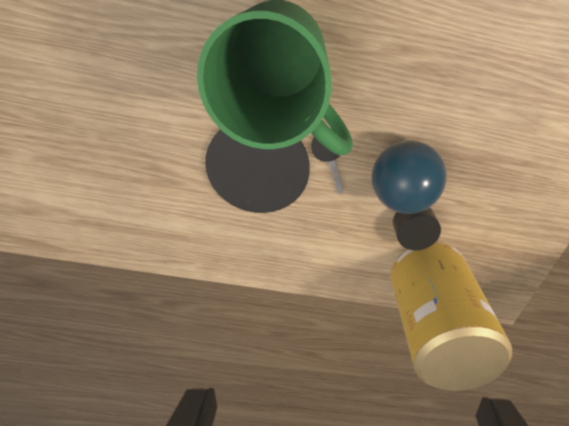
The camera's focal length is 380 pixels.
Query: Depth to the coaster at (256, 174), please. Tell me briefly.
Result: The distance between the lens and the coaster at (256, 174) is 32.1 centimeters.
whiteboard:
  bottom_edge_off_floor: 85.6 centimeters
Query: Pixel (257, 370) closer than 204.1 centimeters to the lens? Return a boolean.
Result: True
